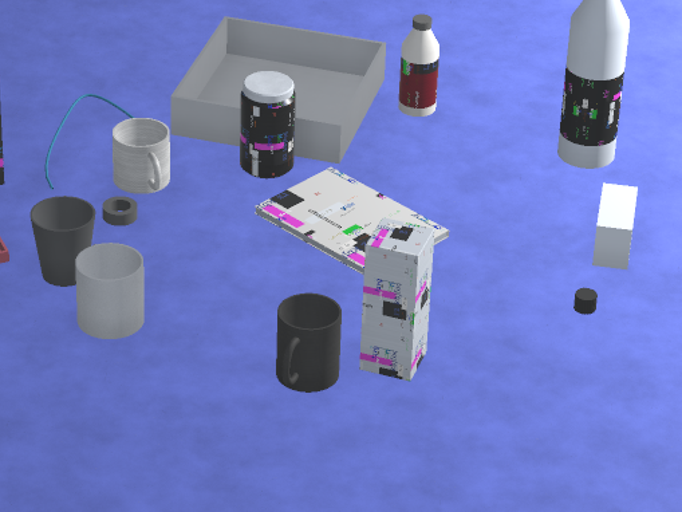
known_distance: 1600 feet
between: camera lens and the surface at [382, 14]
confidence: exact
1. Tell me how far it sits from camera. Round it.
1600 feet can't be right. It looks like about 13 feet.
